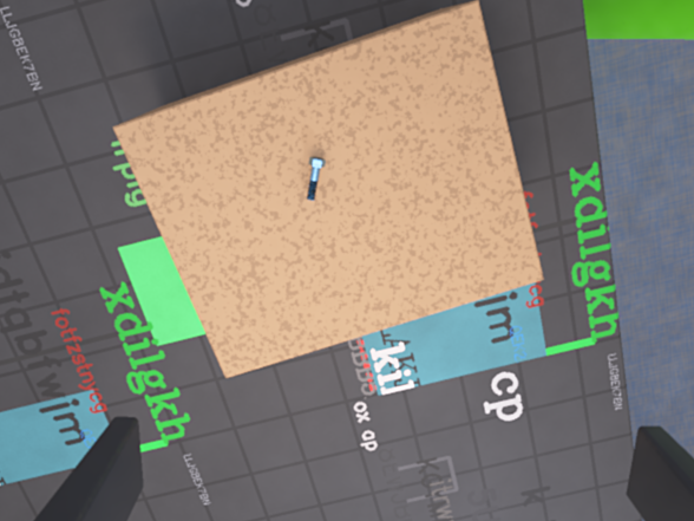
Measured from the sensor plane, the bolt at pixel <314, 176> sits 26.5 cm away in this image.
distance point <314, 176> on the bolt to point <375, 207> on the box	3.2 cm.
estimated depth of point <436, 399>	41.2 cm.
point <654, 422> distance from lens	128 cm.
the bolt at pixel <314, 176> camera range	26.5 cm.
